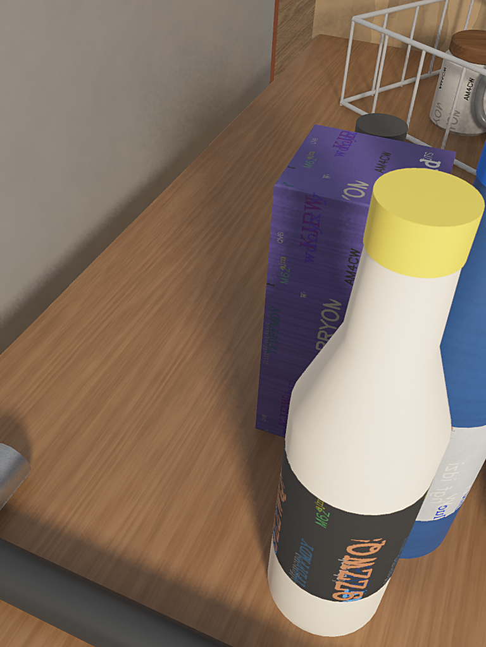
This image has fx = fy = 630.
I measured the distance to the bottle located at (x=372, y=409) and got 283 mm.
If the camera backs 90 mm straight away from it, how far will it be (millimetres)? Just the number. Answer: 373
